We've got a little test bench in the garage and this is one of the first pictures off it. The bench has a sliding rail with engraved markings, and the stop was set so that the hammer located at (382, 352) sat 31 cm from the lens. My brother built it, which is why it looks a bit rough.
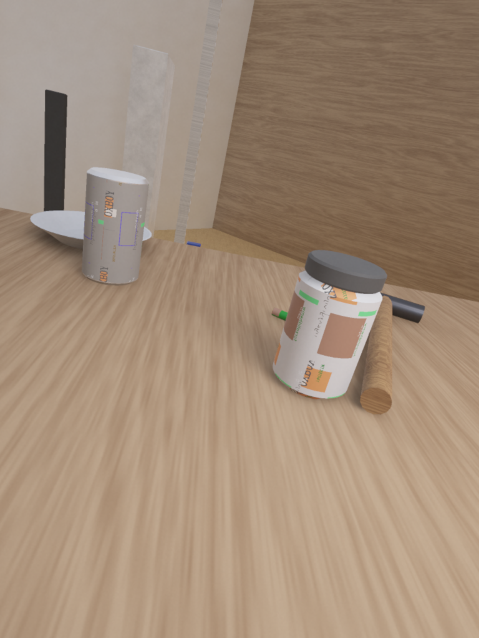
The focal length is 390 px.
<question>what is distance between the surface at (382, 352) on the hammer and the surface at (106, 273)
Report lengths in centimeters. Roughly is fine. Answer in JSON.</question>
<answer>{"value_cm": 25}</answer>
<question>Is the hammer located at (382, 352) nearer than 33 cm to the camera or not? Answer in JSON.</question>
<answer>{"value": true}</answer>
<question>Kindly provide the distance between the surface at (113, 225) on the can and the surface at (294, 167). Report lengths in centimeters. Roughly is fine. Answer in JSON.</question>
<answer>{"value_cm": 276}</answer>
